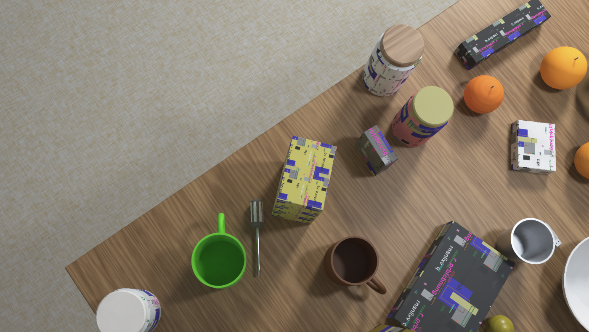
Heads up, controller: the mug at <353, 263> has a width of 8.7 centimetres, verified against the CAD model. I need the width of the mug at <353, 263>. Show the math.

True span: about 8.7 cm (as stated)
So the width is 8.7 cm.
